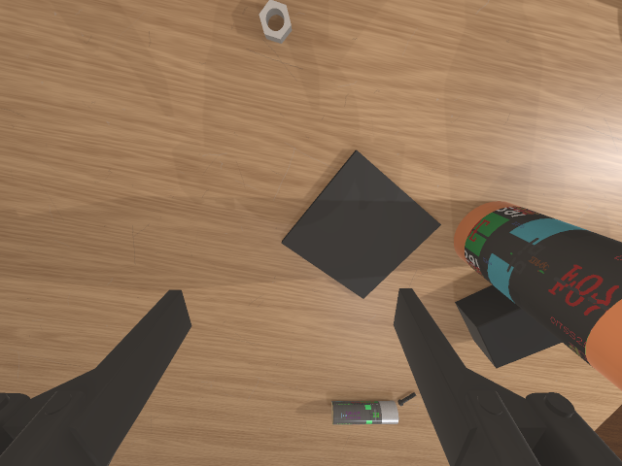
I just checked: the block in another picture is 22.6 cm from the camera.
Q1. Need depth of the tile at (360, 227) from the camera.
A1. 19.2 cm

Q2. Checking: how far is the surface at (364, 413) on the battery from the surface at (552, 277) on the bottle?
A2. 22.8 cm

